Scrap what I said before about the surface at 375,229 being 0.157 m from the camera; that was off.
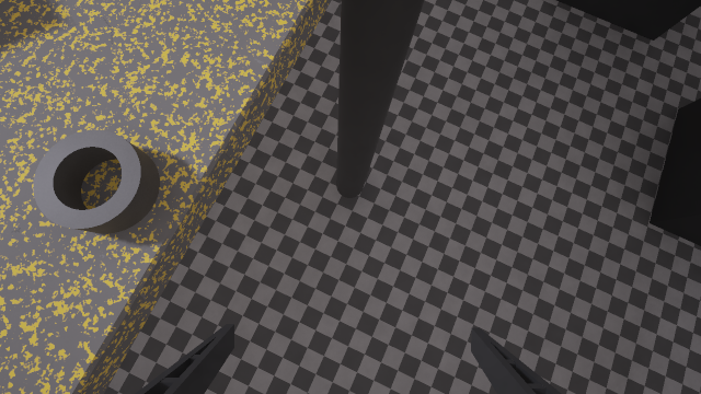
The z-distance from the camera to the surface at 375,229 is 1.121 m.
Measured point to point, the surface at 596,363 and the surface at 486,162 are 0.705 m apart.
